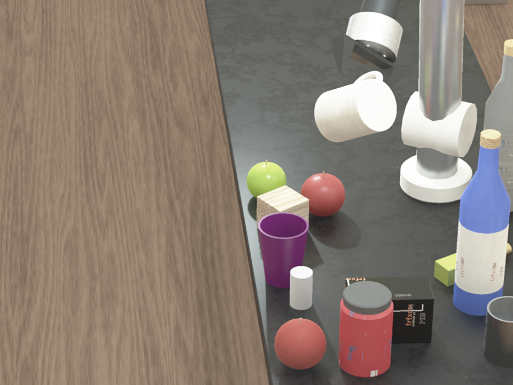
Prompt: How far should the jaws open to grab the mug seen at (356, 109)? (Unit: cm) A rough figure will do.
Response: approx. 8 centimeters

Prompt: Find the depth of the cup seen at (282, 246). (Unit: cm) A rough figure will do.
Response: approx. 285 centimeters

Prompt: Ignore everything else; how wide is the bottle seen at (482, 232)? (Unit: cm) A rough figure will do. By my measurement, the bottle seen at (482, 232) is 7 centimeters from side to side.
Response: 7 centimeters

